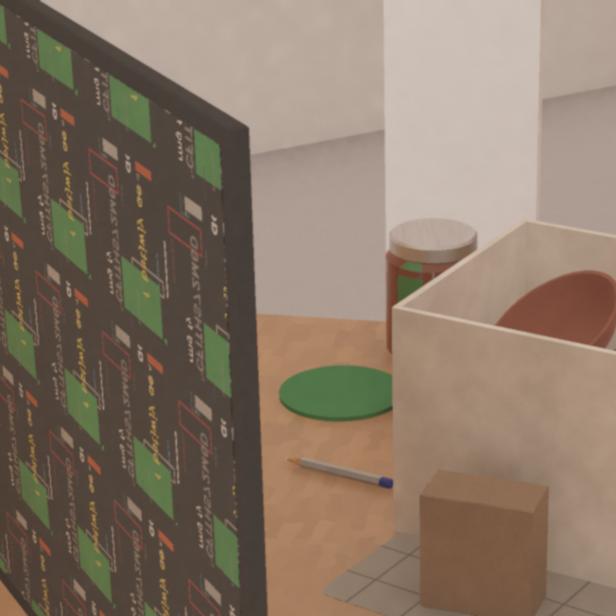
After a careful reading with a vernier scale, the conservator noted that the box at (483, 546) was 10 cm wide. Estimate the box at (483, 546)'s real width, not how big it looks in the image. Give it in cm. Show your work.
Actual size = 10.0 cm (from the question)
Answer: 10.0 cm
